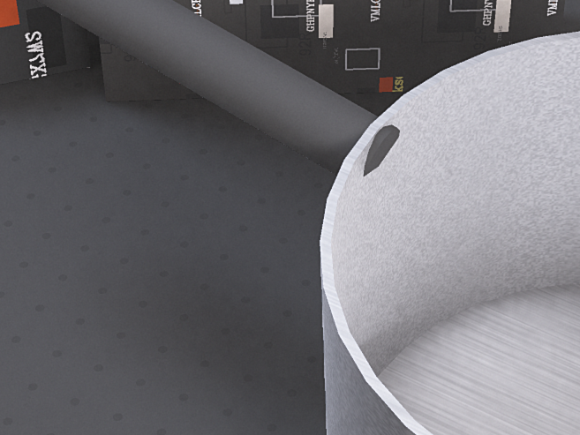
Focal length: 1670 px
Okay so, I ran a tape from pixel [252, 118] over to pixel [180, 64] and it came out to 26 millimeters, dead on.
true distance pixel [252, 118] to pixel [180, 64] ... 26 millimeters
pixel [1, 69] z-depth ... 636 millimeters
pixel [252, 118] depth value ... 471 millimeters
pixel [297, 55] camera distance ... 622 millimeters
